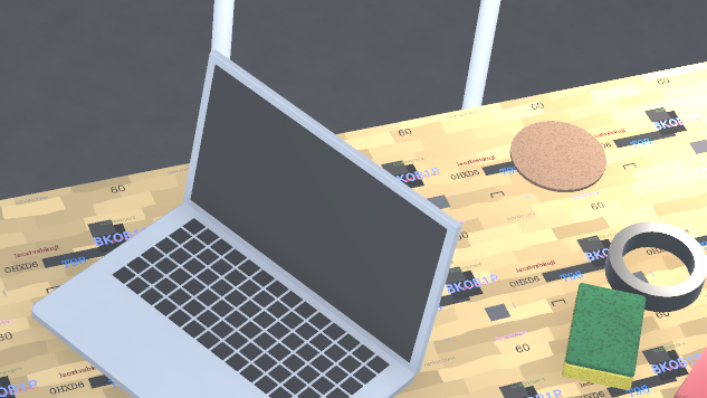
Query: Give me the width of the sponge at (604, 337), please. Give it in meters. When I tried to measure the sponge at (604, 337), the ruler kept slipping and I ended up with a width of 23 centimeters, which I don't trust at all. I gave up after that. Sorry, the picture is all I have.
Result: 0.07
